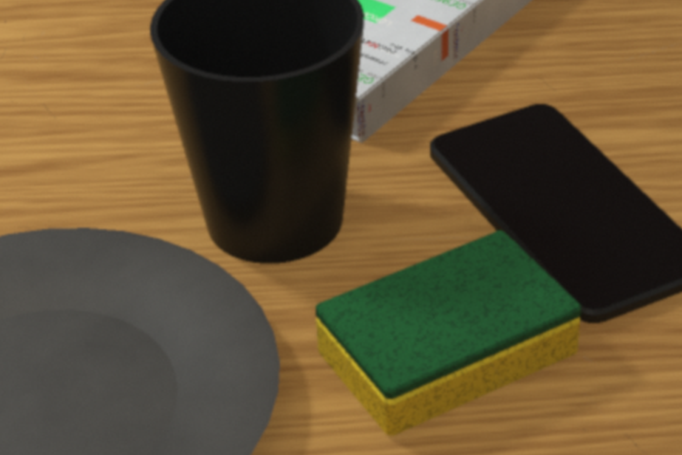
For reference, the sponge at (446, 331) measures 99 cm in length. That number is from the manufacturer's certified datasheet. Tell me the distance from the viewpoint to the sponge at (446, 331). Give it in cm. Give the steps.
99 cm can't be right, so I'll go by the picture.
Physical size ≈ 9.9 cm
Endpoints: (339, 377), (555, 280)
Size in the image = sqrt((555 - 339)^2 + (377 - 280)^2) = 237 px
Focal length ≈ 1600 px
Distance from the camera = focal length * physical size / size in the image = 1600 * 9.9 / 237 = 66.8 cm
